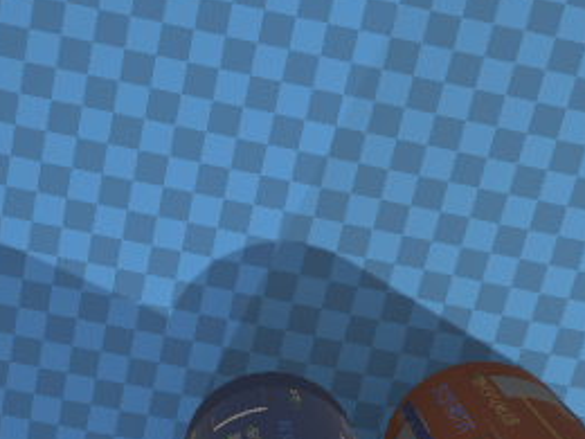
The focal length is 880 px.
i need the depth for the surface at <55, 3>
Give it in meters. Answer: That's 0.31 metres.
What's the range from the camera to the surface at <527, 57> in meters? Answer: The depth is 0.33 metres.
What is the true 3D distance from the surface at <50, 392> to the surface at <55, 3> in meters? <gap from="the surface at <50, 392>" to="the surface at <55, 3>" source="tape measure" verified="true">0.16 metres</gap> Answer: You said it's 0.16 metres.
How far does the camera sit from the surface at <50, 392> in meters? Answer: 0.36 metres from the camera.
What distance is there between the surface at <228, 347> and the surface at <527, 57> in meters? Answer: I get 0.17 metres.
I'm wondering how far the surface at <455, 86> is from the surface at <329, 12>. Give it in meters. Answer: Straight line: 0.06 metres.
